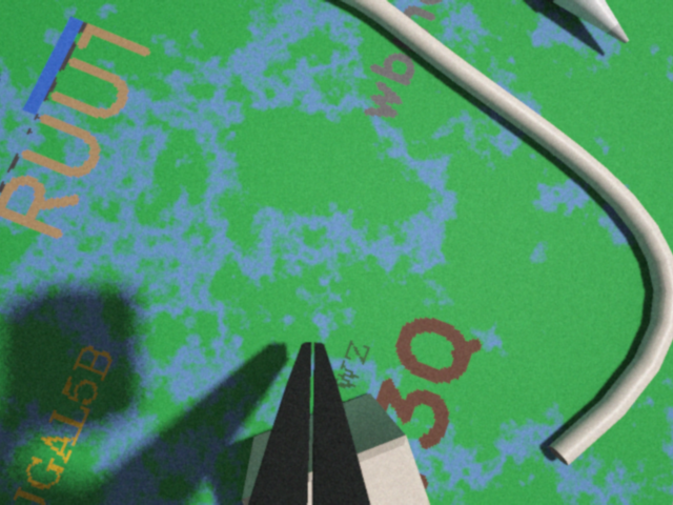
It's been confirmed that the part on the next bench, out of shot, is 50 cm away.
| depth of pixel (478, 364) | 13 cm |
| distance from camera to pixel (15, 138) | 12 cm |
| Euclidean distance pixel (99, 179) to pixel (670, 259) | 19 cm |
